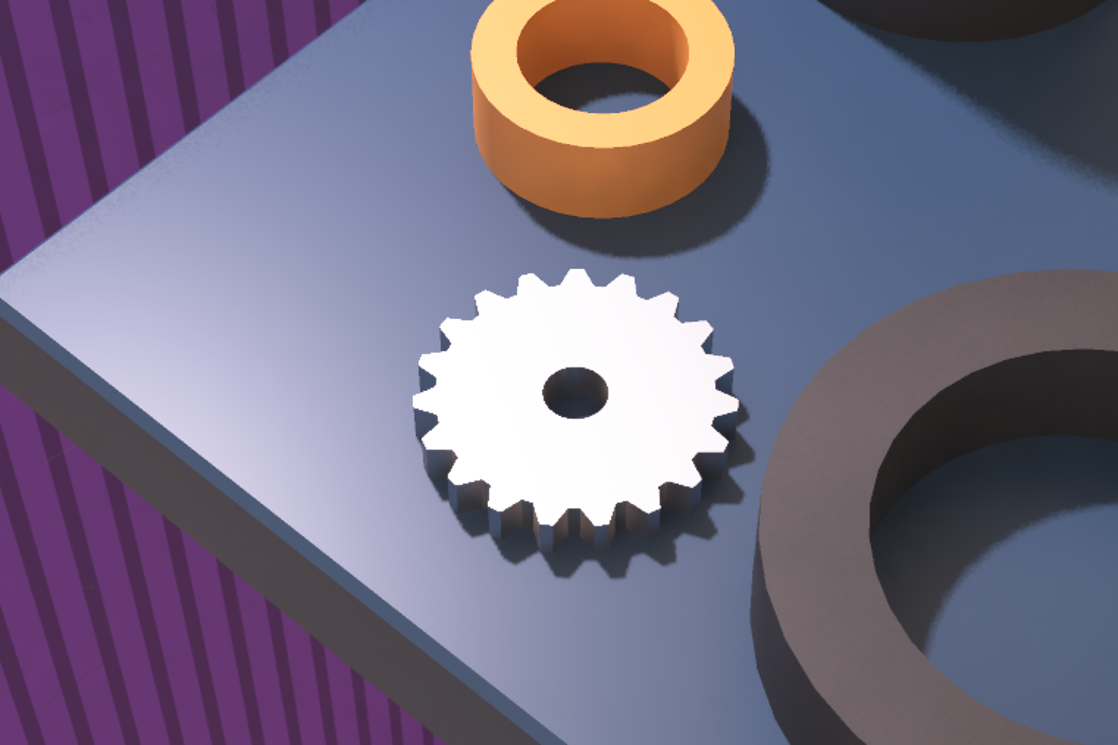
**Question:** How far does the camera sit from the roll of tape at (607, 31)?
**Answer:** 492 millimeters

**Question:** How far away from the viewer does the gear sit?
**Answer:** 432 millimeters

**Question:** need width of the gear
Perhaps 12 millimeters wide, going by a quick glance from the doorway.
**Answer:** 55 millimeters

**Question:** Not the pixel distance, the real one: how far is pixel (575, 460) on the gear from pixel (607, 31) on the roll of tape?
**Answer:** 102 millimeters

